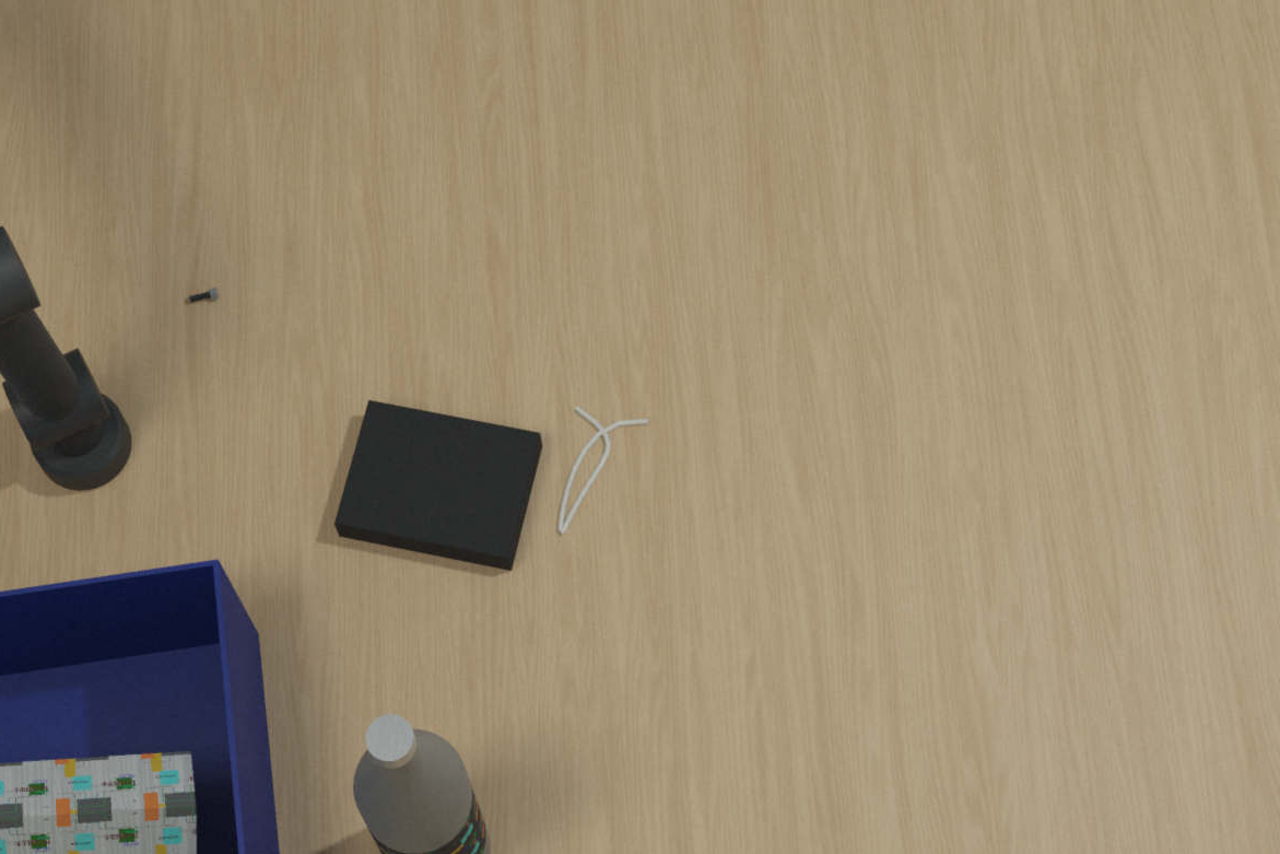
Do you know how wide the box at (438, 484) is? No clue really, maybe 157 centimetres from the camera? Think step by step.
Depth: about 194.8 cm
Opposite edges: (350, 466), (528, 502)
Apparent size = sqrt((528 - 350)^2 + (502 - 466)^2) = 182 px
Focal length: about 2570 px
Actual size = depth * apparent size / focal length = 194.8 * 182 / 2570 = 13.8 cm
